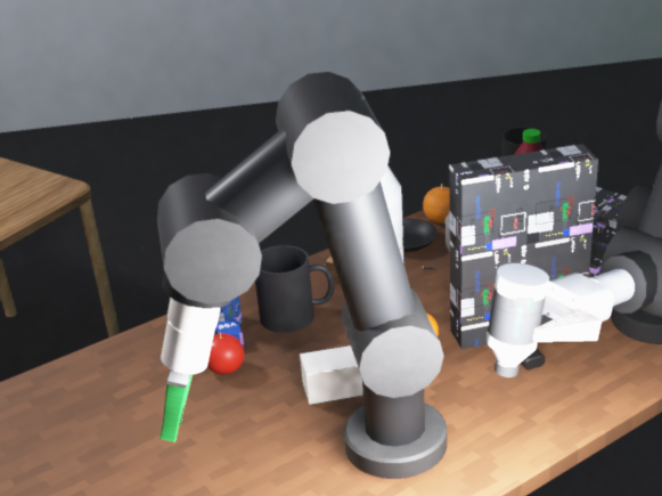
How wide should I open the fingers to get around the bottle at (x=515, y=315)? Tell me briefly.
For the bottle at (x=515, y=315), the width is 0.2 feet.
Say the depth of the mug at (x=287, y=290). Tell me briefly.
The camera is separated from the mug at (x=287, y=290) by 5.6 feet.
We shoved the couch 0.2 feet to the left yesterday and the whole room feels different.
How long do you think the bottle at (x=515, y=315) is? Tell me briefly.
The longest visible dimension of the bottle at (x=515, y=315) is 0.5 feet.
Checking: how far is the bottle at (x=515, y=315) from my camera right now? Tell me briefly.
The bottle at (x=515, y=315) has a depth from the camera of 4.3 feet.
